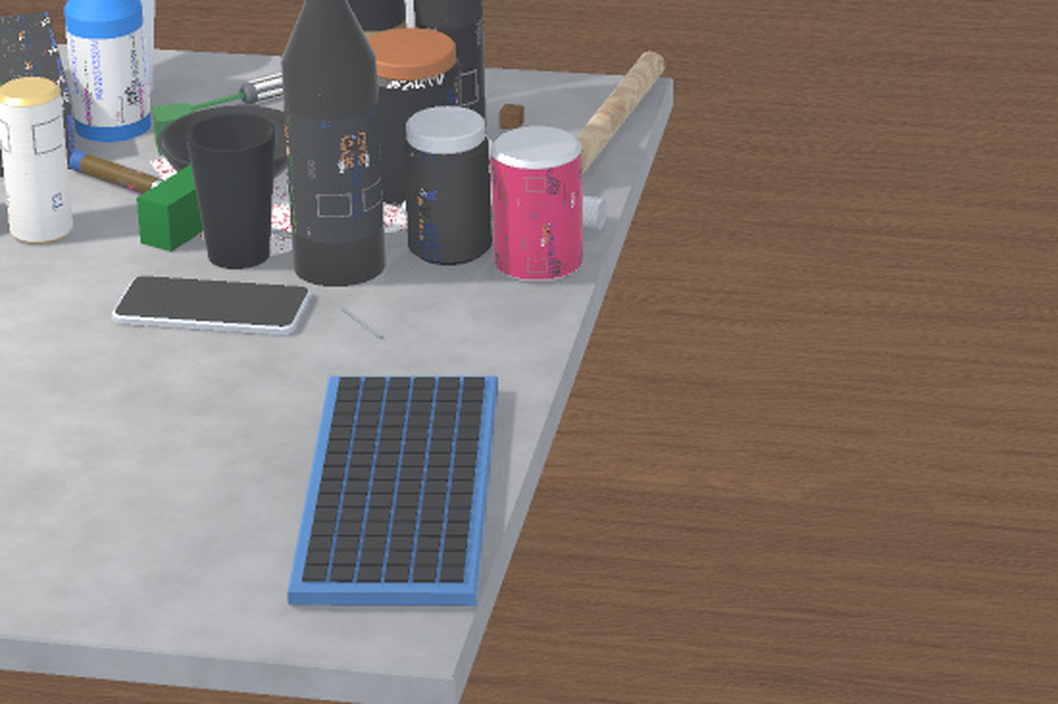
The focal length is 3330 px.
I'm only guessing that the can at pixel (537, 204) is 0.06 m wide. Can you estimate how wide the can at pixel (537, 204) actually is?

Somewhere near 0.07 m.

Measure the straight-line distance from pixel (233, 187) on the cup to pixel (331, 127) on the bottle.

Estimated: 0.11 m.

